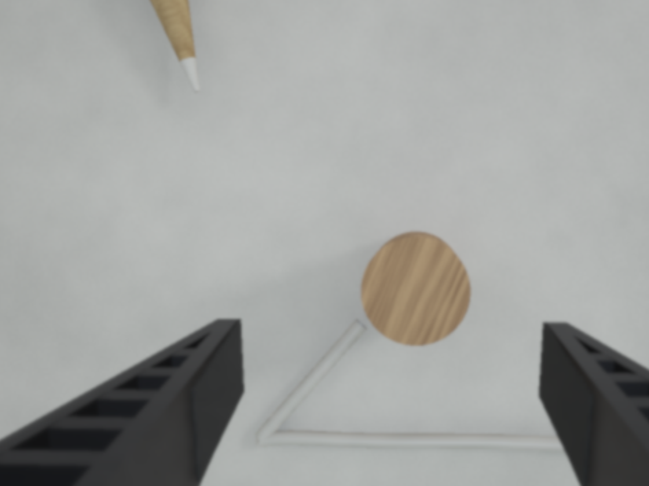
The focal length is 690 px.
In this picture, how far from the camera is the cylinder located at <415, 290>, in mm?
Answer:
184 millimetres
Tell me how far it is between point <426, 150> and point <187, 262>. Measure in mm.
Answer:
88 millimetres
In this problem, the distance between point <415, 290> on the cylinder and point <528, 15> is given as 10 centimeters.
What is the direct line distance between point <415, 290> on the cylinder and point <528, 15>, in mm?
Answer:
100 millimetres
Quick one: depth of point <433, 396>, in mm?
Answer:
228 millimetres
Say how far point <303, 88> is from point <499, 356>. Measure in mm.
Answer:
110 millimetres
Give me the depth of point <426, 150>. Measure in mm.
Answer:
224 millimetres
